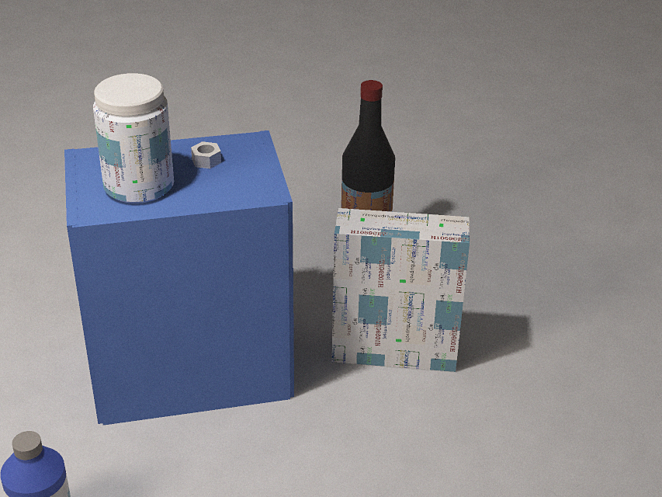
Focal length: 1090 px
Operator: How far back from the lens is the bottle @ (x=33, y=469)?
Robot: 116 centimeters
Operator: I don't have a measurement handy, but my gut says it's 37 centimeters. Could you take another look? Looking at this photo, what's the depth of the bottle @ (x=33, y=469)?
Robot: 116 centimeters
